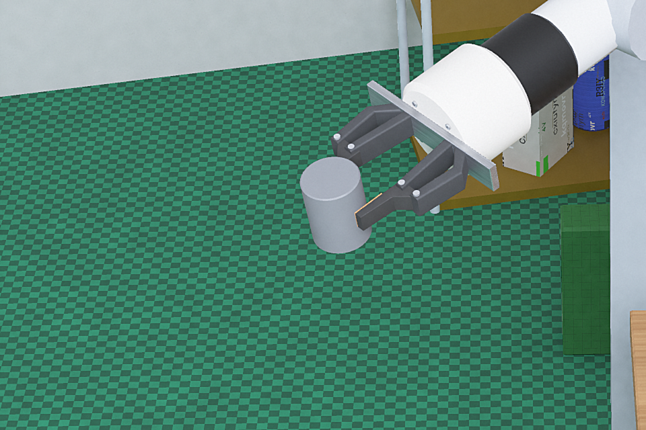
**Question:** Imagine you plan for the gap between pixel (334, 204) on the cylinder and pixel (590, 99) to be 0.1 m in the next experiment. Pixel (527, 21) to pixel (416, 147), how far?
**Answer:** 2.29 m.

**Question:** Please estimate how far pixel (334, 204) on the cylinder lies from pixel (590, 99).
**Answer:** 2.39 m.

